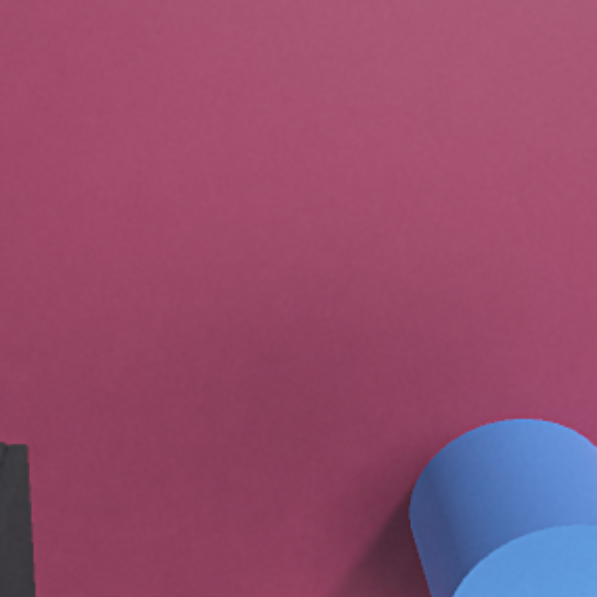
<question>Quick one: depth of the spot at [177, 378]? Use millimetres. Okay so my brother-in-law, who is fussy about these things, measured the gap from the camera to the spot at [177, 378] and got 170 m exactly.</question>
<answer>About 169 mm, going by the photo. Is 170 m a typo?</answer>
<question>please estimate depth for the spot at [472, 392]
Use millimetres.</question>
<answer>174 mm</answer>
